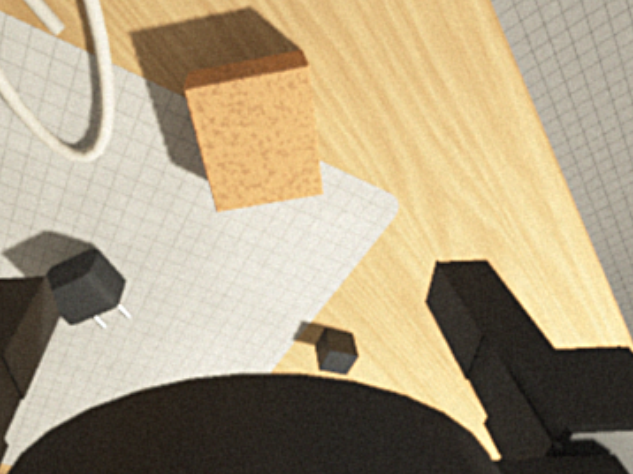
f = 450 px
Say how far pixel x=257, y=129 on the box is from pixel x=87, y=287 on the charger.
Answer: It's about 13.4 centimeters.
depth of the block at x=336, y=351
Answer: Around 30.5 centimeters.
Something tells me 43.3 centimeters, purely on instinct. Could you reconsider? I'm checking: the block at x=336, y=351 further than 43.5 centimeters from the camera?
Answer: no
